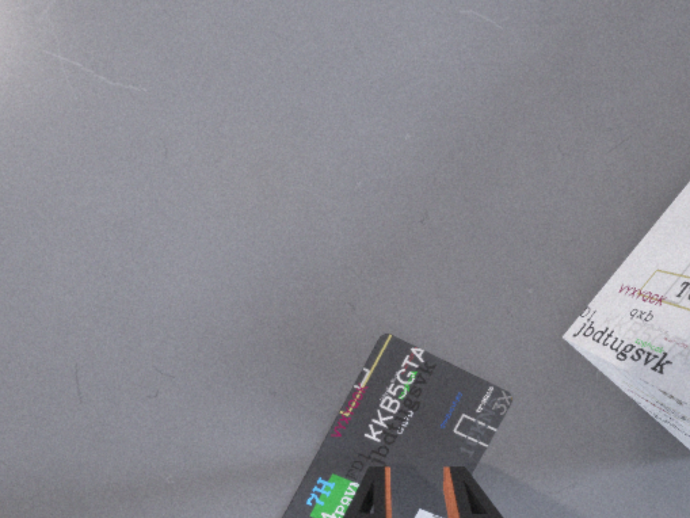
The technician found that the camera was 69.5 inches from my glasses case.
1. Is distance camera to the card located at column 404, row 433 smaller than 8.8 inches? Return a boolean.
True
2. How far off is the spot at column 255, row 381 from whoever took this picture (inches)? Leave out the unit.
6.7
